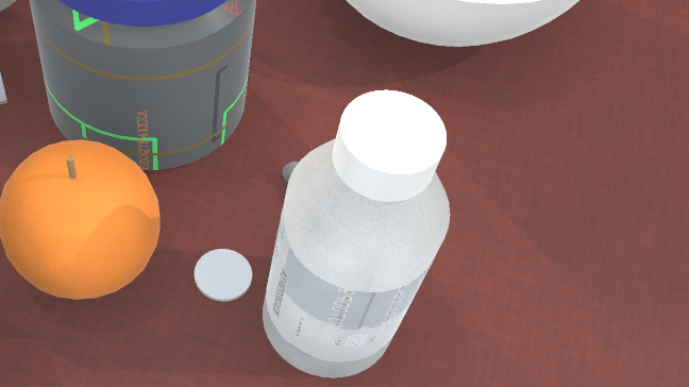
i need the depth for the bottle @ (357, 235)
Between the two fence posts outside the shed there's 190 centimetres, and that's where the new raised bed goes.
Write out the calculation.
Real span ≈ 4.9 cm
Endpoints: (285, 196), (428, 268)
Span in the image = √((428 − 285)² + (268 − 196)²) = 160 px
Focal length ≈ 850 px
Depth = focal length × real span ÷ span in the image = 850 × 4.9 ÷ 160 = 26.0 cm
